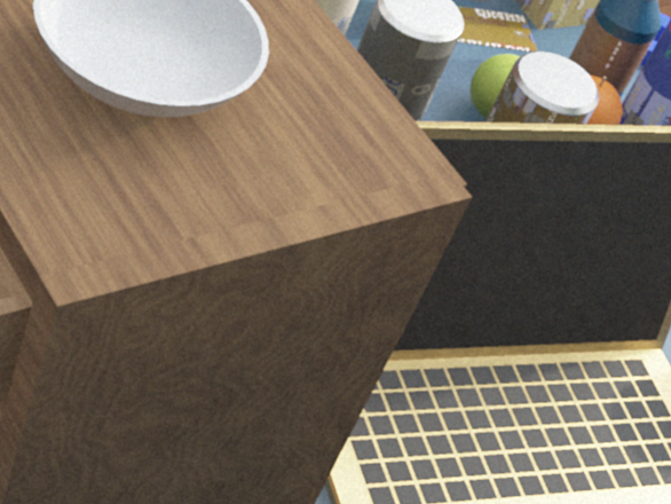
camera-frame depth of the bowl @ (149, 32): 0.79 m
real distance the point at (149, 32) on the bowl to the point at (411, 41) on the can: 0.49 m
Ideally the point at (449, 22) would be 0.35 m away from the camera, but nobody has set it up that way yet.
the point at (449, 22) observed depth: 1.27 m
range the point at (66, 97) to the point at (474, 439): 0.47 m
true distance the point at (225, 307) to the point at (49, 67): 0.15 m
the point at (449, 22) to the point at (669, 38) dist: 0.21 m
